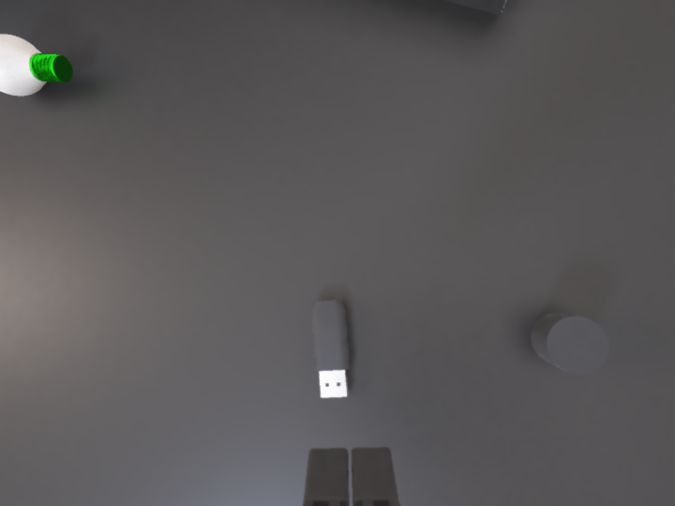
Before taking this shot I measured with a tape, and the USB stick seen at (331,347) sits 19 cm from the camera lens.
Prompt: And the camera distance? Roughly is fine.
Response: 19 cm

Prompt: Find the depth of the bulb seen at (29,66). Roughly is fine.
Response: 22 cm

